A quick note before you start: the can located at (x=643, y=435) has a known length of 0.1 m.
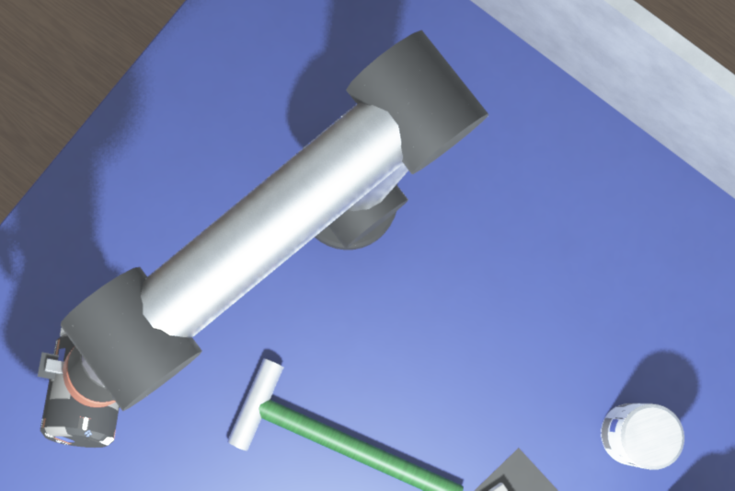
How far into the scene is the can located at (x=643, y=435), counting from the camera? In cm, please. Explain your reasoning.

Real size = 10.0 cm (your figure)
Edges: (602, 428), (684, 442)
Size in pixels = √((684 - 602)² + (442 - 428)²) = 83 px
Focal length ≈ 1370 px
Distance = focal length · real size / size in pixels = 1370 · 10.0 / 83 = 165.1 cm
